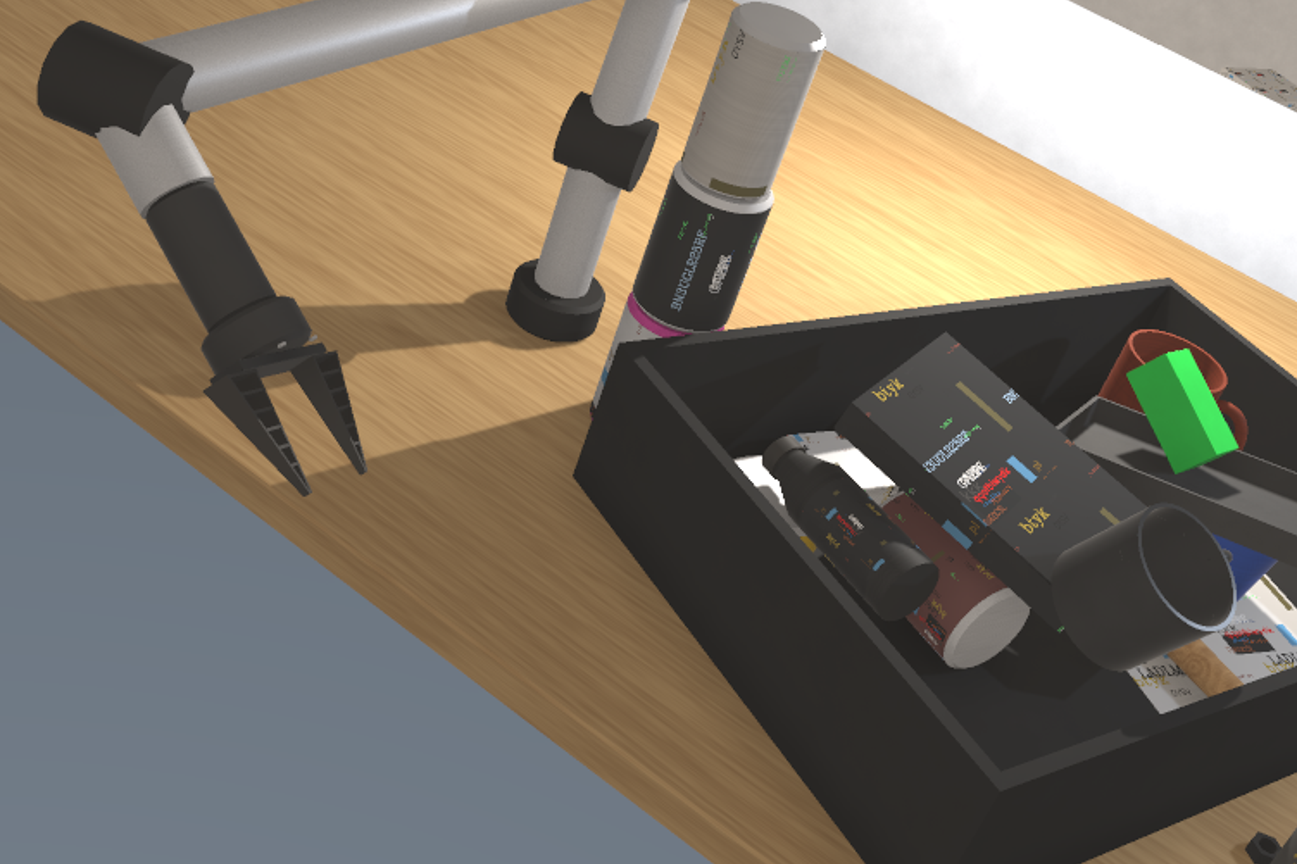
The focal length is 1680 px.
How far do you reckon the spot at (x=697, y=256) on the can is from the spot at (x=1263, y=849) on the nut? It's about 21.1 in.
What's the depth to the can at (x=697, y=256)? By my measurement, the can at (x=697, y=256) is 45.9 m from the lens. That 45.9 m doesn't fit this picture. I'd estimate 45.9 in.
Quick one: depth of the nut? I'd estimate 43 in.
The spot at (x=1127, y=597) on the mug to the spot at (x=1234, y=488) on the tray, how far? Looks like 11.6 in.
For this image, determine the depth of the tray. Depth: 50.5 in.
